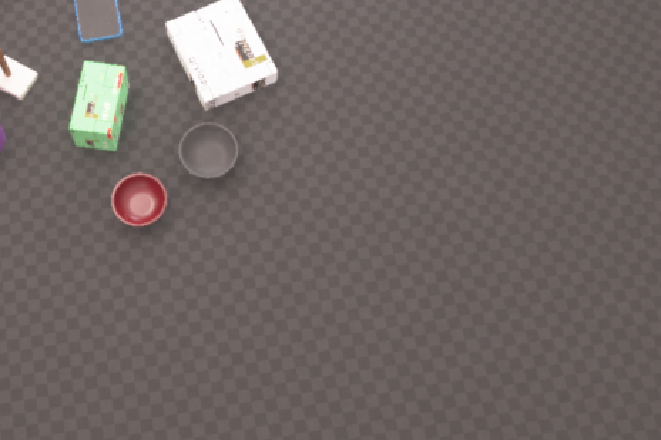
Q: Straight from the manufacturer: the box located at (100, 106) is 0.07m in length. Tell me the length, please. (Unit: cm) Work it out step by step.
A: Physical size = 7.0 cm (from the question)
No estimate is needed, so the answer is 7.0 cm.
